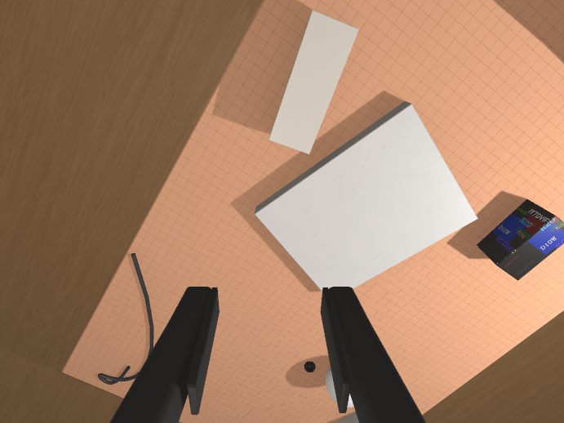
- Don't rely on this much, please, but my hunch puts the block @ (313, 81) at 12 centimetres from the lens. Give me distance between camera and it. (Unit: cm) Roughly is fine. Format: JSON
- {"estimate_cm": 32}
